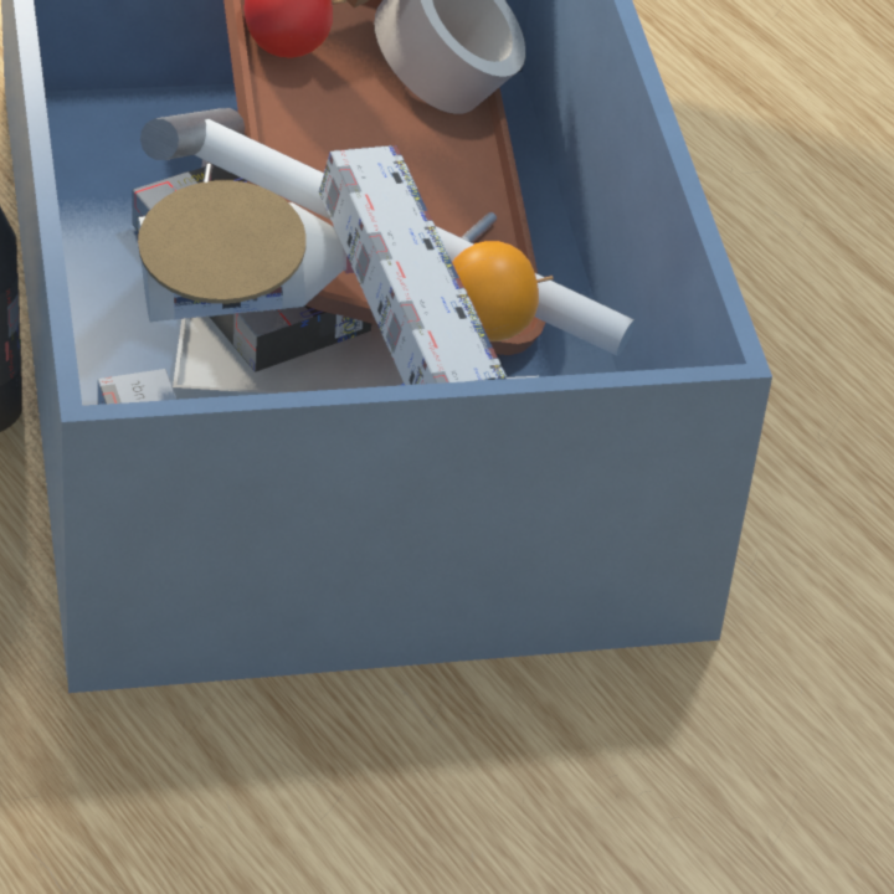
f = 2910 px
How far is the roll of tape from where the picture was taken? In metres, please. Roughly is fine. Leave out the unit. 2
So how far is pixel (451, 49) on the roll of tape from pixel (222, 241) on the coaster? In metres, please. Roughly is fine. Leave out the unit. 0.3
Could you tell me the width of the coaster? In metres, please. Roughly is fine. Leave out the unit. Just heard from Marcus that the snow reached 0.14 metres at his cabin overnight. 0.1
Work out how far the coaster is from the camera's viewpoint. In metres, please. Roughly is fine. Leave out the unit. 1.8
